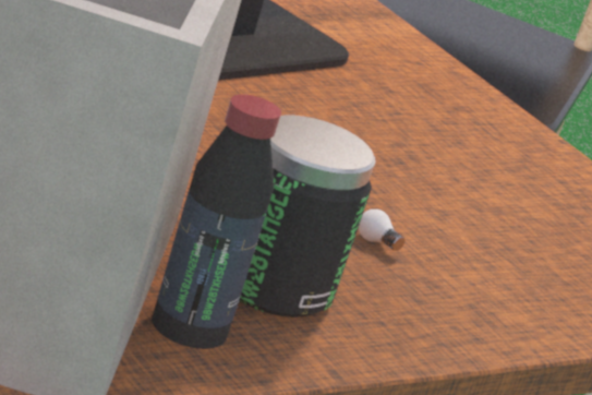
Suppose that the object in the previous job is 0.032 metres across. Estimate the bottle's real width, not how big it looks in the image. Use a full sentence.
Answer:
The bottle measures 0.046 metres across.
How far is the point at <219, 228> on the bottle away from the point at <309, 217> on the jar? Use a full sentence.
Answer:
Going straight from the point at <219, 228> on the bottle to the point at <309, 217> on the jar covers 0.082 metres.
